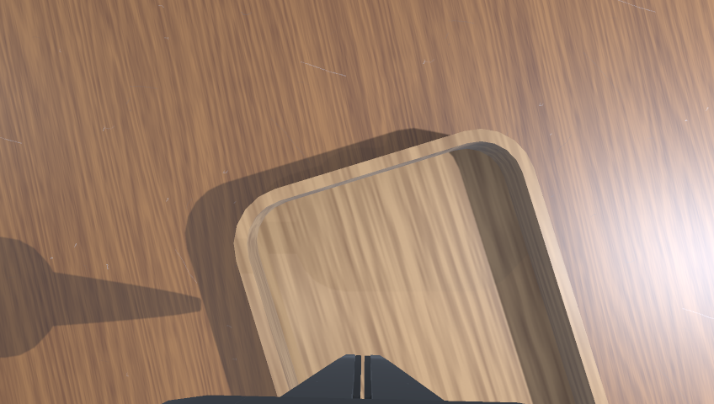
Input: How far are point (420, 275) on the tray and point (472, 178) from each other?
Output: 0.055 m.
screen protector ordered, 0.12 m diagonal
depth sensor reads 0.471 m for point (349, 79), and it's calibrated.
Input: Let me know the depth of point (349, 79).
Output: 0.471 m.
